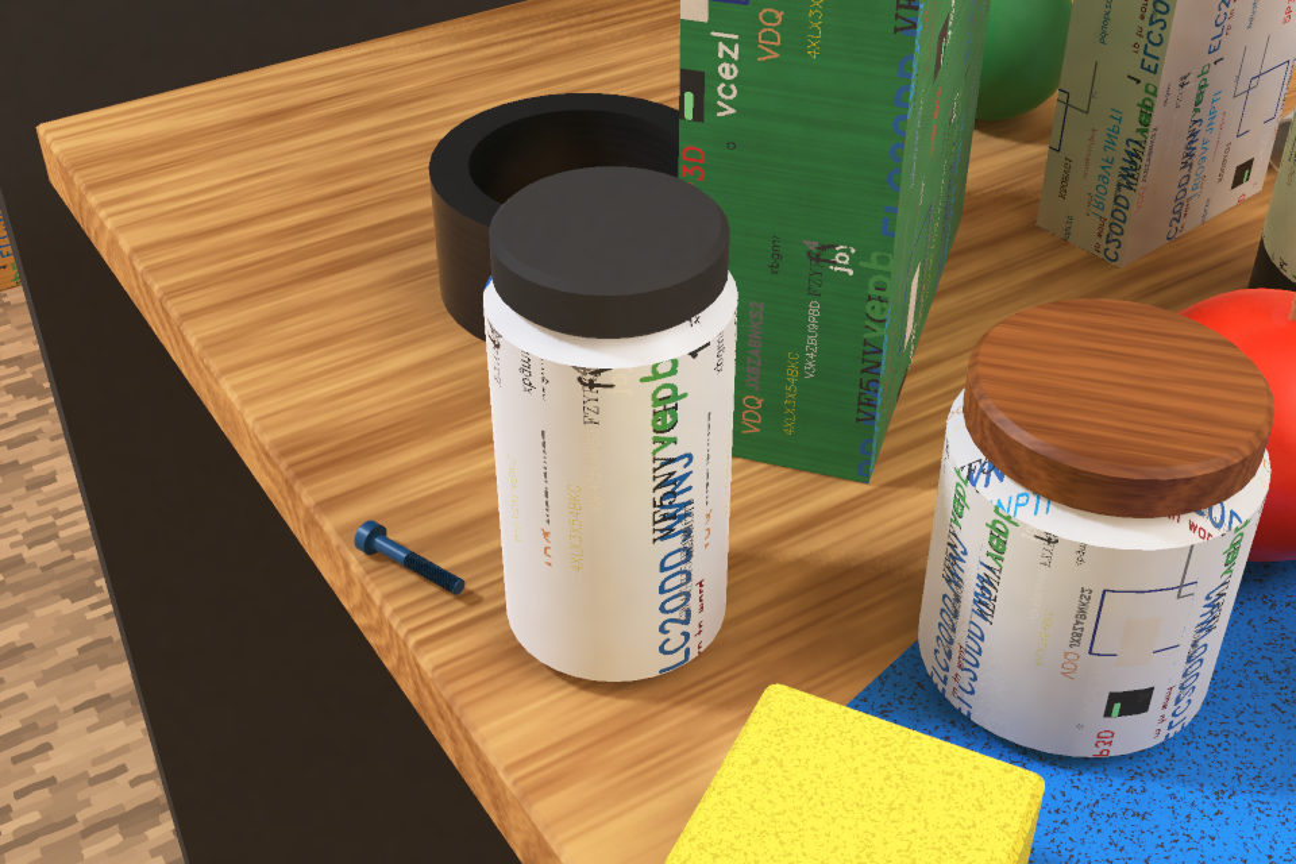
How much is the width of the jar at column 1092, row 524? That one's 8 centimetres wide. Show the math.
Physical size ≈ 8.0 cm (your figure)
No estimate is needed, so the answer is 8.0 cm.
